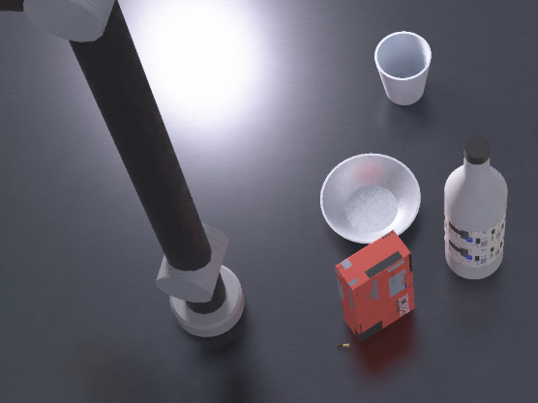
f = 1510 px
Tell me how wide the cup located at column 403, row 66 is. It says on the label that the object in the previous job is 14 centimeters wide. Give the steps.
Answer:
Distance from the camera ≈ 206.9 cm
Edges: (377, 68), (428, 68)
Span in the image = 428 - 377 = 51 px
Actual span = distance from the camera · span in the image / focal length = 206.9 · 51 / 1510 = 7.0 cm
